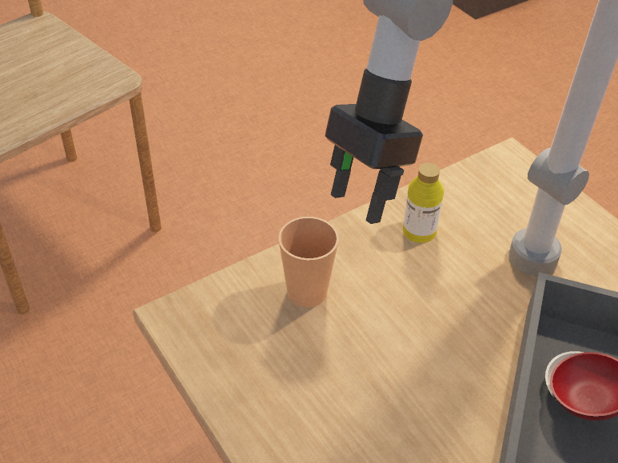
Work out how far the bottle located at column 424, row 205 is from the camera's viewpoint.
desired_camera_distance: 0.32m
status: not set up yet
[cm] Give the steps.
Real span ~ 5.1 cm
Endpoints: (406, 199), (441, 205)
Apparent span = sqrt((441 - 406)**2 + (205 - 199)**2) = 36 px
Focal length ~ 820 px
Depth = focal length * real span / apparent span = 820 * 5.1 / 36 = 116.2 cm
